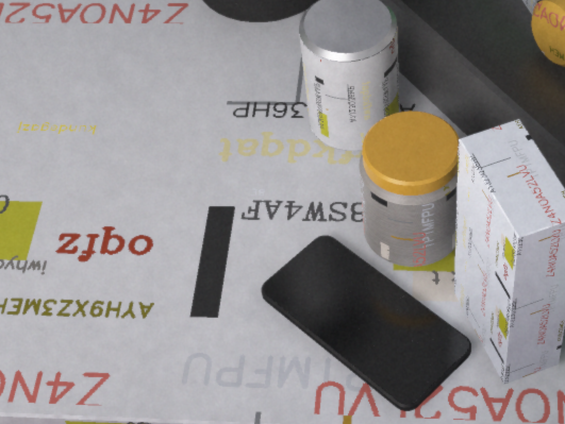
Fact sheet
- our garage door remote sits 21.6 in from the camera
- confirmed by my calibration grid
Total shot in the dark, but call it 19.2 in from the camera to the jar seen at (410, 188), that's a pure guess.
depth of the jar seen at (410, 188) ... 32.8 in.
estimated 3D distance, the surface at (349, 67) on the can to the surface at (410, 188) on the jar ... 4.7 in.
